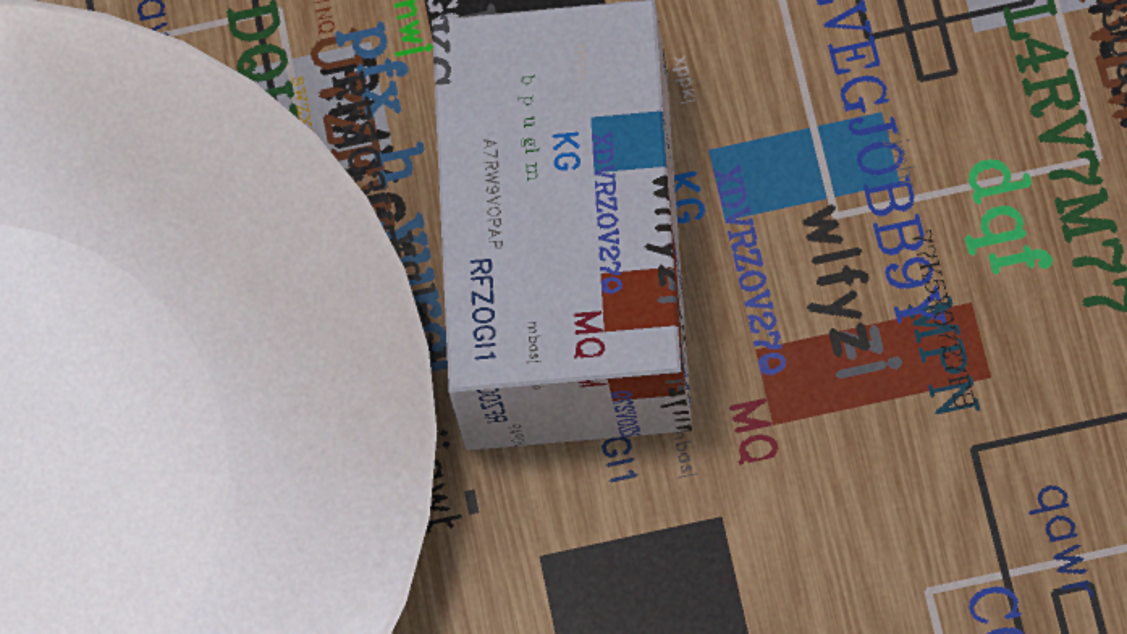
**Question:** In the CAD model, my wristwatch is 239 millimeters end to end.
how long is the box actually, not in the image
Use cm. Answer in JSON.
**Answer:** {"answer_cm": 10.8}

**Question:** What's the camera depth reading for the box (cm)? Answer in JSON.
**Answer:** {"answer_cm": 114.9}

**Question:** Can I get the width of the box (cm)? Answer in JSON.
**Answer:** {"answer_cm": 5.7}

